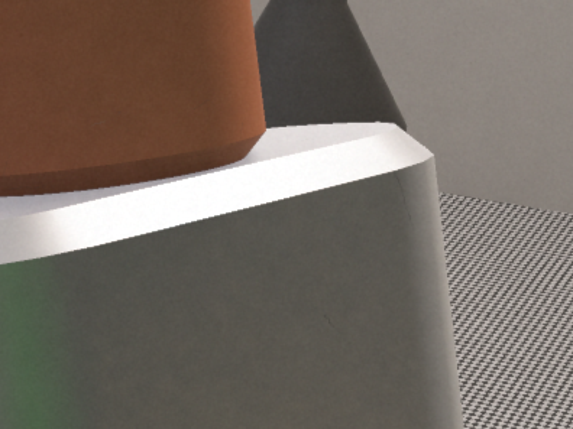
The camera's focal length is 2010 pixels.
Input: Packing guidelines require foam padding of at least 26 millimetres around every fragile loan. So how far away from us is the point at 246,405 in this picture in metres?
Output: 0.239 m.
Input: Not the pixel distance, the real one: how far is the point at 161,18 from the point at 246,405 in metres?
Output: 0.047 m.
